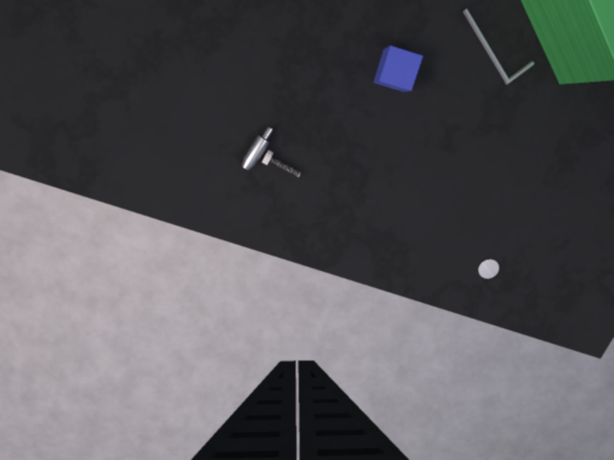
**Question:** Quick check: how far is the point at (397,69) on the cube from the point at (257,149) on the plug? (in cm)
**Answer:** 12.8

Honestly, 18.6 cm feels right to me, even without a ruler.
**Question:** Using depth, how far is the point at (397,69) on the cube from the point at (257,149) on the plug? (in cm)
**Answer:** 12.8

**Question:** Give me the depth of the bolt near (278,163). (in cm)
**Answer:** 36.7

